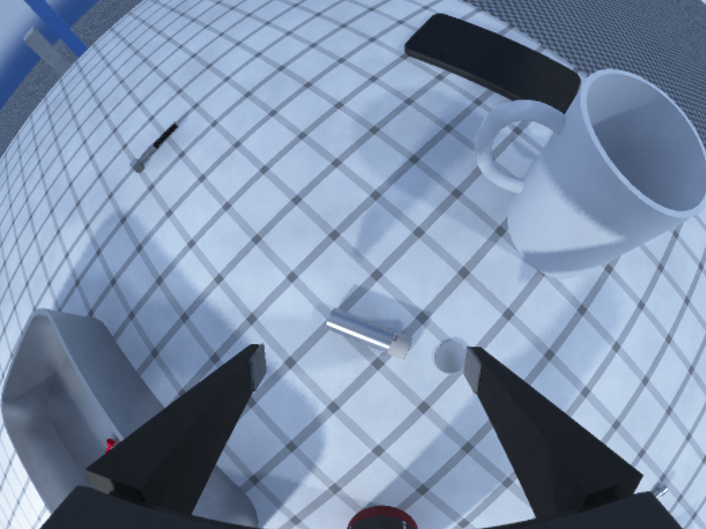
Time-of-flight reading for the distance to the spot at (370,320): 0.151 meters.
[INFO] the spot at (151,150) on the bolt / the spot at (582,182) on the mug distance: 0.229 meters
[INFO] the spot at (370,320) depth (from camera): 0.151 meters
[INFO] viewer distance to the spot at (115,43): 0.253 meters
